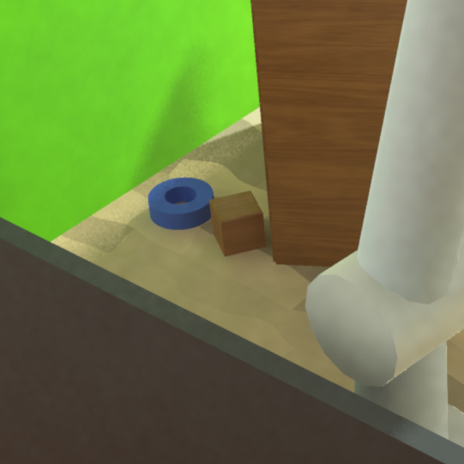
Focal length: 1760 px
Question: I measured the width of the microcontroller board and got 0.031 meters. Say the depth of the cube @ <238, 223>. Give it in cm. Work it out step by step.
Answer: Real size ≈ 4.9 cm
Edge pixels: (213, 229), (262, 217)
Size in pixels = √((262 − 213)² + (229 − 217)²) = 50 px
Distance from the camera = focal length × real size / size in pixels = 1760 × 4.9 / 50 = 172.5 cm
